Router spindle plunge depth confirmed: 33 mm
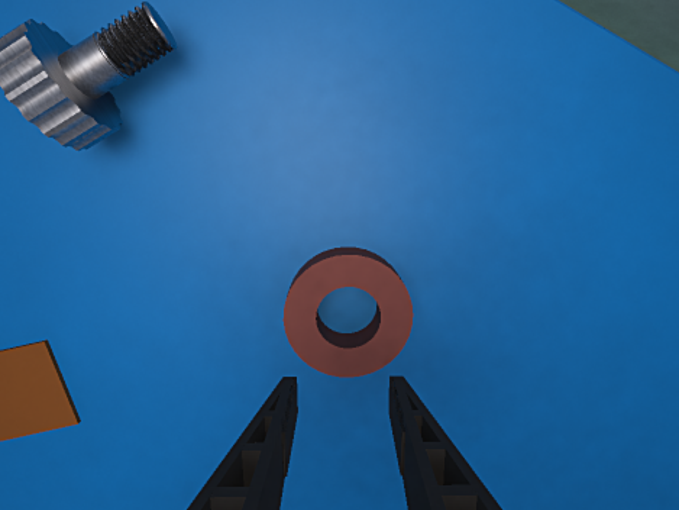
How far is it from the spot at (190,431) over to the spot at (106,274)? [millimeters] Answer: 98 mm
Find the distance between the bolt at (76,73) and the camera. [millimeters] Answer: 169 mm
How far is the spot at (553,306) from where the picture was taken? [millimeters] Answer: 231 mm
